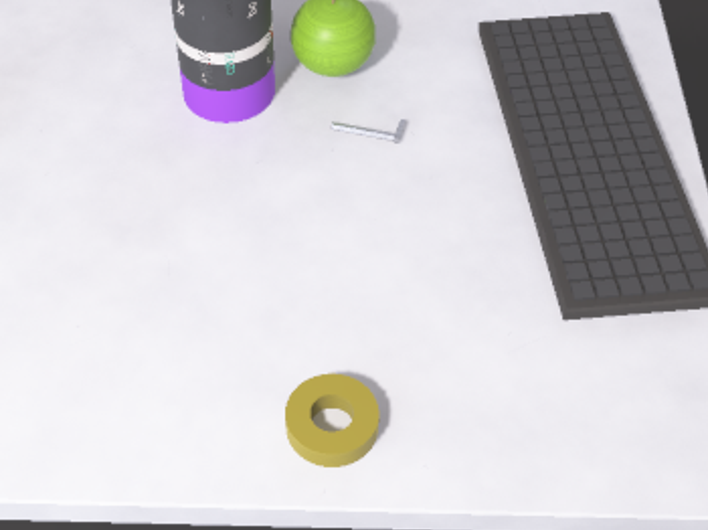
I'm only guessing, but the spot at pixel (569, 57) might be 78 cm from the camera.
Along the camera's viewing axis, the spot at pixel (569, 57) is 112.2 cm out.
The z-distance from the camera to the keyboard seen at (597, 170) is 102.8 cm.
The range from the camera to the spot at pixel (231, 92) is 105.7 cm.
